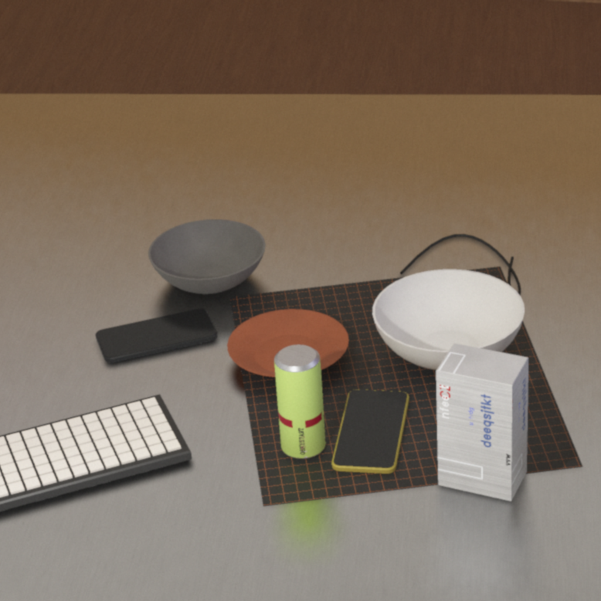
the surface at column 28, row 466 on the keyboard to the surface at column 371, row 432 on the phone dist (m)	0.41
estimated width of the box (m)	0.1
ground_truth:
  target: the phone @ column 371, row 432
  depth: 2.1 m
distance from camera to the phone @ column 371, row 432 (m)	2.1
